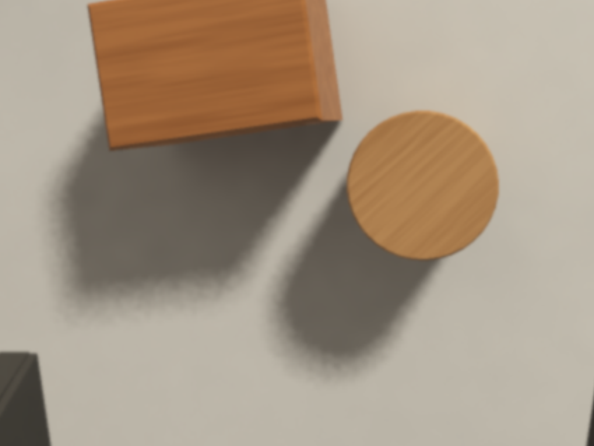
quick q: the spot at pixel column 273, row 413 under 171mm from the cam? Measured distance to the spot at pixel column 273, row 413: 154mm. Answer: Yes
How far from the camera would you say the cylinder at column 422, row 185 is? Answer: Around 119mm
